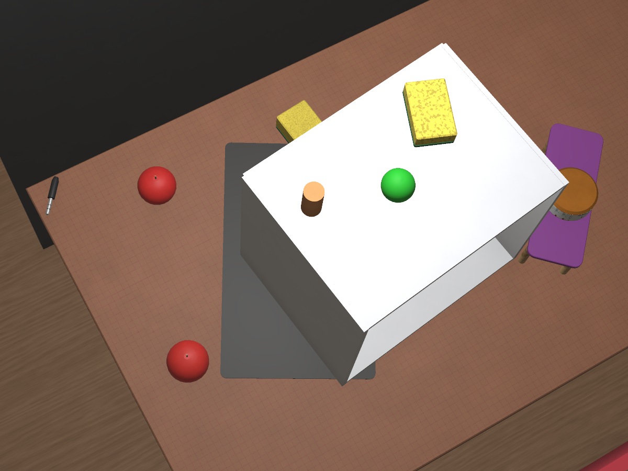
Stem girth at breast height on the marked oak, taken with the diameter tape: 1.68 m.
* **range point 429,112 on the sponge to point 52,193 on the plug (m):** 0.68
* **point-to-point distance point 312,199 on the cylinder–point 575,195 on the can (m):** 0.53
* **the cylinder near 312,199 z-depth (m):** 1.5
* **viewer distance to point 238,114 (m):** 1.96
